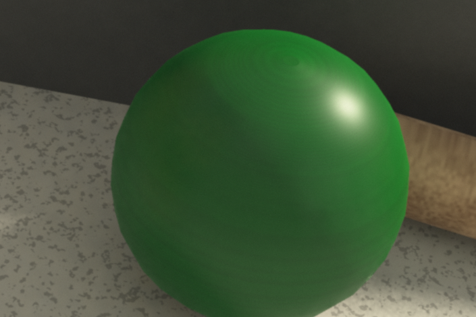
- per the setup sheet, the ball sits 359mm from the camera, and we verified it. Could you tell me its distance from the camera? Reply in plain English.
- No need to estimate: it's 359mm.
